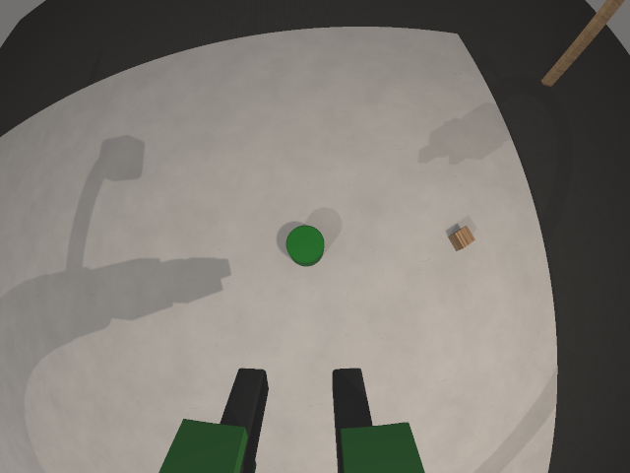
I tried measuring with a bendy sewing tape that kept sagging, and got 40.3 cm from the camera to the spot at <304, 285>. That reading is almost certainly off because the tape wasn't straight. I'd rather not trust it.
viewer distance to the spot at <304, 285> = 38 cm
